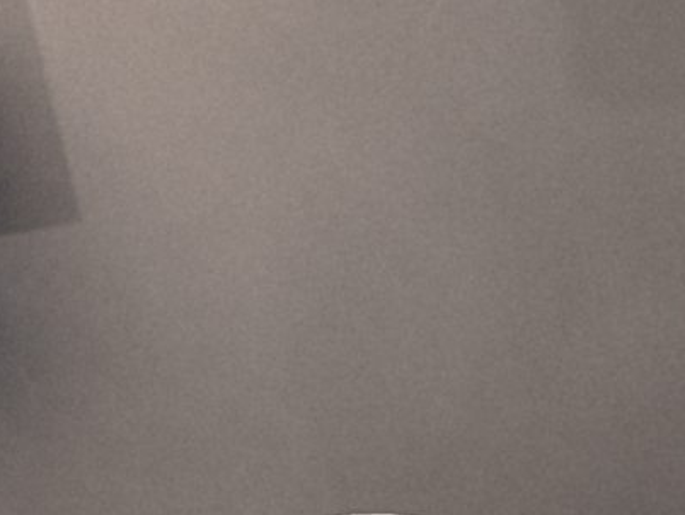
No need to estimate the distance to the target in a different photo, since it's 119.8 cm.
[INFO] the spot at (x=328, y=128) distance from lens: 11.3 cm
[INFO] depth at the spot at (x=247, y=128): 11.2 cm
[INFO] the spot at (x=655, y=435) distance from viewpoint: 12.9 cm
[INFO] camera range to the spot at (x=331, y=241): 11.7 cm
